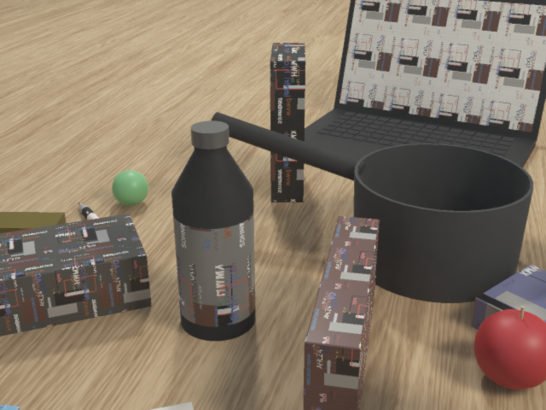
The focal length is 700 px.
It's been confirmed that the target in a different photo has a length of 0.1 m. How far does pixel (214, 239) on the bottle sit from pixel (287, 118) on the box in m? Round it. It comes to 0.28 m.
